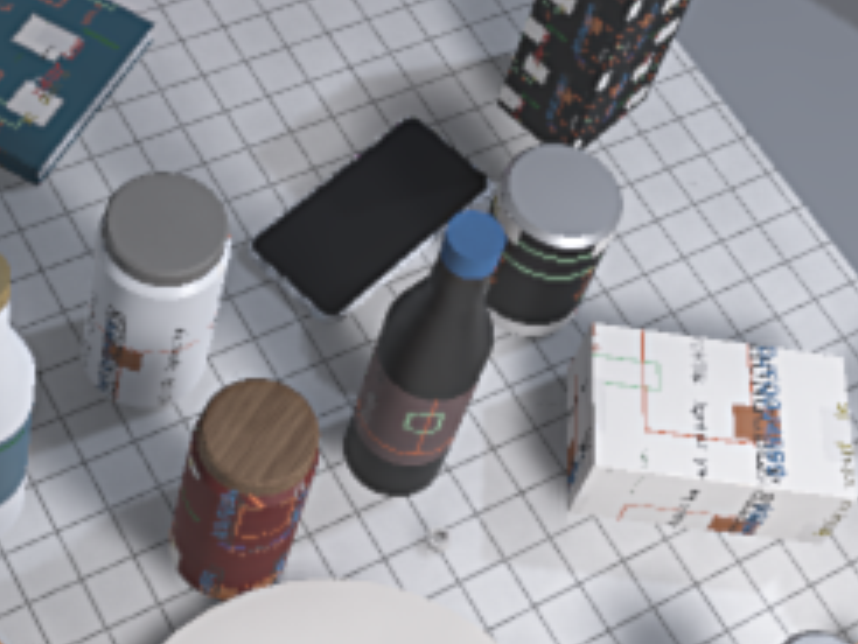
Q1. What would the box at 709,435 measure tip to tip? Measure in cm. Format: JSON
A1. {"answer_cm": 16.4}

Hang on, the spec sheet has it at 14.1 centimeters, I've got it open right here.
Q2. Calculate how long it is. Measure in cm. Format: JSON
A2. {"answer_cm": 14.1}

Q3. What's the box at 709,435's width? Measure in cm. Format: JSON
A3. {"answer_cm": 9.3}

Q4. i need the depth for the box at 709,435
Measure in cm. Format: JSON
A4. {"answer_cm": 101.6}

